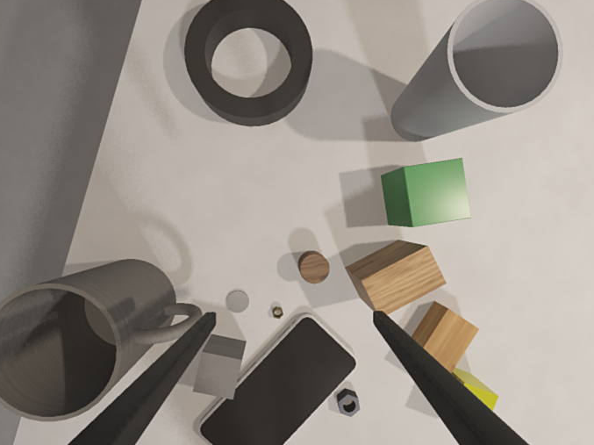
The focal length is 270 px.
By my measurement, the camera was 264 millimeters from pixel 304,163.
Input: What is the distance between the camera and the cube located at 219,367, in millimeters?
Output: 229 millimeters from the camera.
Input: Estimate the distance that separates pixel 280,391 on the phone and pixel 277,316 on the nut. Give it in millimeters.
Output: Straight line: 69 millimeters.
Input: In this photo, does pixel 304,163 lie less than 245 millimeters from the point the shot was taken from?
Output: No.
